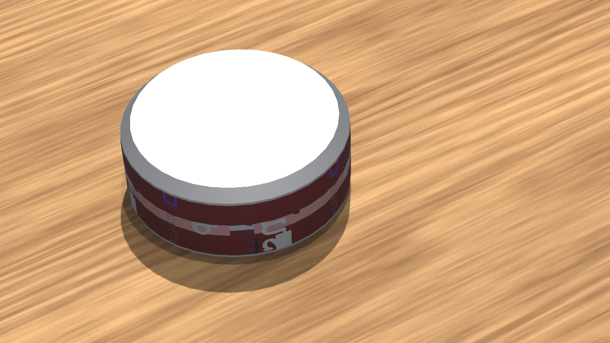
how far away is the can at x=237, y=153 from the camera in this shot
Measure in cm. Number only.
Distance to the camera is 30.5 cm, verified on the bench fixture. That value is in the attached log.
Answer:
30.5
